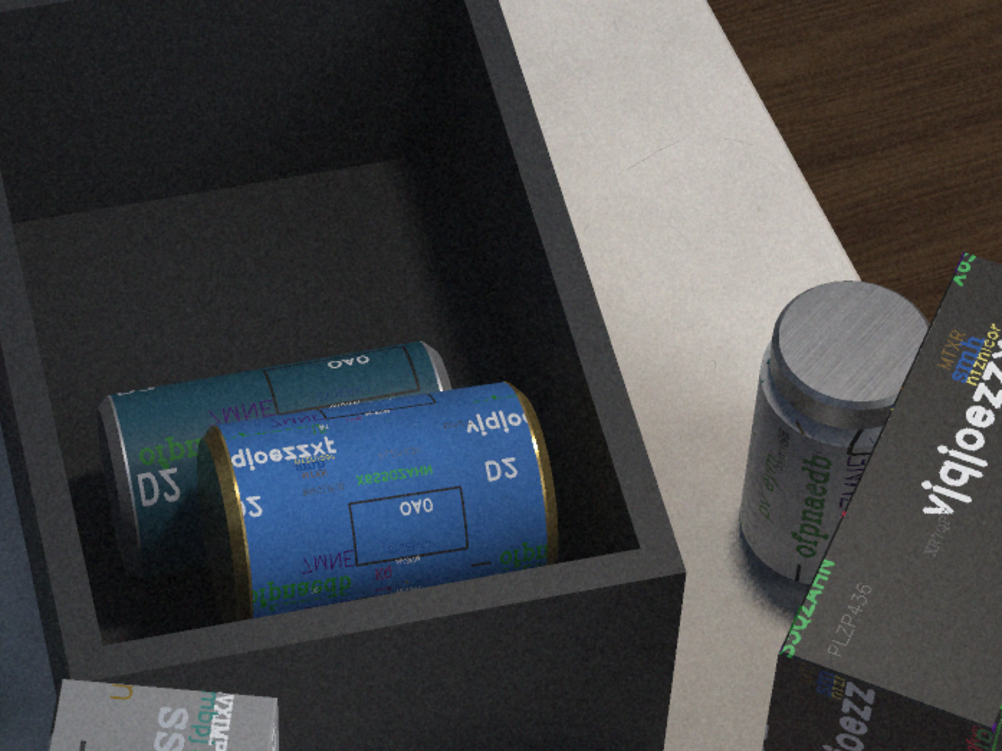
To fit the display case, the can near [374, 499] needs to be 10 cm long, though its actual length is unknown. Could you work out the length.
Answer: 12 cm
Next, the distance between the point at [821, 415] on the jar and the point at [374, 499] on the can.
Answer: 16 cm
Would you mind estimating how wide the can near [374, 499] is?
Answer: 6 cm
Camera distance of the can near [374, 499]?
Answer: 123 cm
